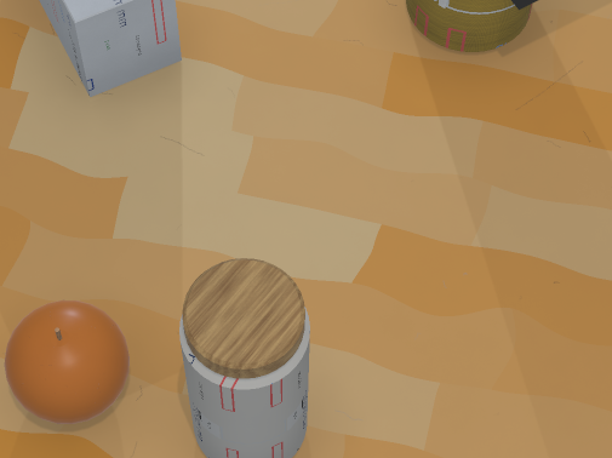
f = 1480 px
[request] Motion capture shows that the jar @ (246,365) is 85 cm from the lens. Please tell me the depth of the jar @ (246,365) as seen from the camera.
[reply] It's 85 cm.
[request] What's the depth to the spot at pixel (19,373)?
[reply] That's 97.3 cm.
